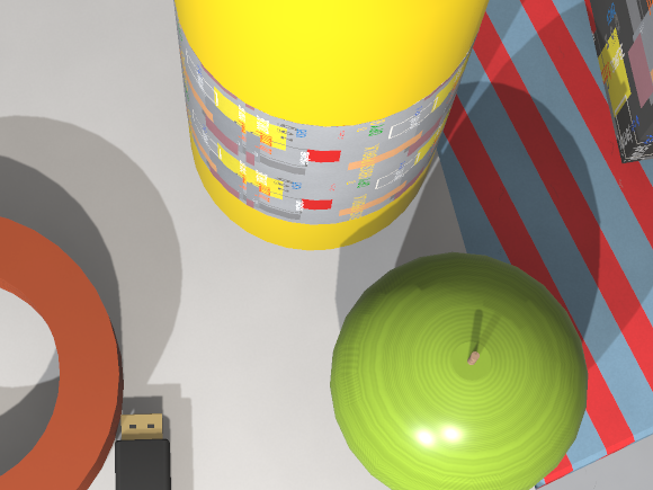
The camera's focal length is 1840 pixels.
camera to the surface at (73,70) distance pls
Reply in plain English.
Along the camera's viewing axis, the surface at (73,70) is 26.1 inches out.
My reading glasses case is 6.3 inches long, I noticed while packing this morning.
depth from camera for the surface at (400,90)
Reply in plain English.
The surface at (400,90) sits 19 inches from the camera.
